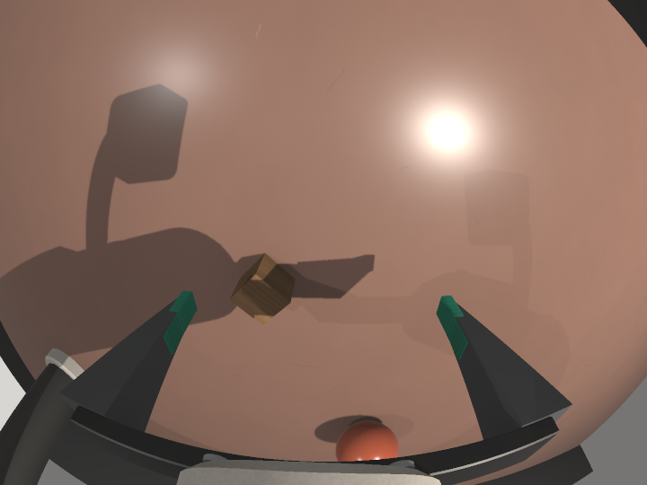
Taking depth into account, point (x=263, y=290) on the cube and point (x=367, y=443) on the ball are 17.3 centimetres apart.
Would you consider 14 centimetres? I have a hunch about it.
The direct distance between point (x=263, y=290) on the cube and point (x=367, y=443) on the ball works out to 17.3 centimetres.
